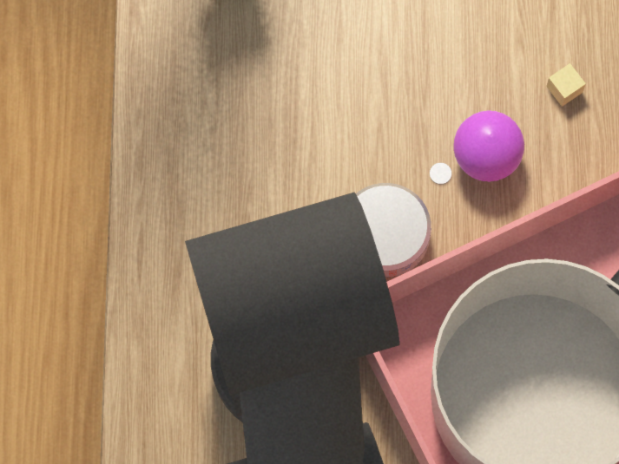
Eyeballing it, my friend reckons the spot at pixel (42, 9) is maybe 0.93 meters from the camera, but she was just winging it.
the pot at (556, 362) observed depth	1.89 meters
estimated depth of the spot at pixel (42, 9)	2.79 meters
